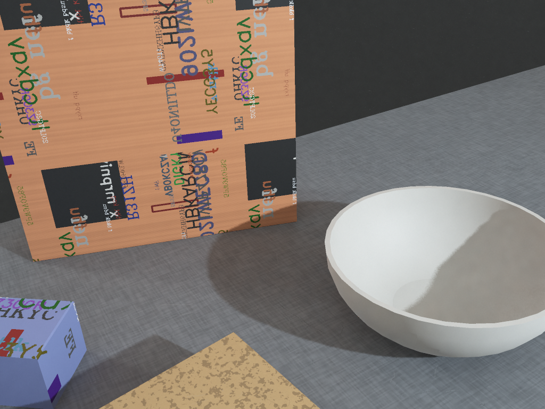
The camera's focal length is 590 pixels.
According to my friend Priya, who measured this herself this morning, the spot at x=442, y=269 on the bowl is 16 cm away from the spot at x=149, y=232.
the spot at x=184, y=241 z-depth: 33.6 cm
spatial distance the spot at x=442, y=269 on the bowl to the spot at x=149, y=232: 16 cm
